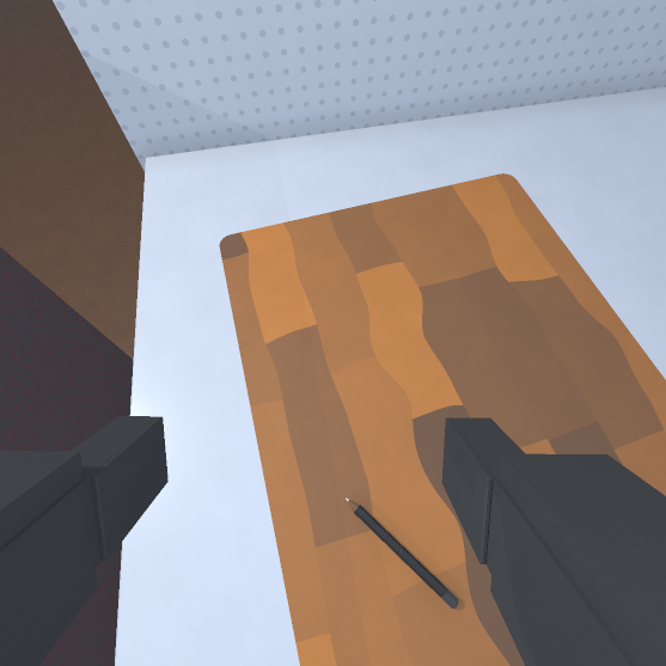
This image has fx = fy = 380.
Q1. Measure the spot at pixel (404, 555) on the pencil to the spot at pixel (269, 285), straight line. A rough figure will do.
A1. 11 inches

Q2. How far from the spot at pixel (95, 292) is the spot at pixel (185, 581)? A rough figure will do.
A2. 43 inches

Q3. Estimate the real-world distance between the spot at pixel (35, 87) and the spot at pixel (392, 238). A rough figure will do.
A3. 82 inches

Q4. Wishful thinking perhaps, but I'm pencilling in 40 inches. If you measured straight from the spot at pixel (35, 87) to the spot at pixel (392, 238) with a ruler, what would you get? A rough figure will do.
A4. 82 inches

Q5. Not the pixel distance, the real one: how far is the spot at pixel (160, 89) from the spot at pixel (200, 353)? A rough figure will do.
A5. 13 inches

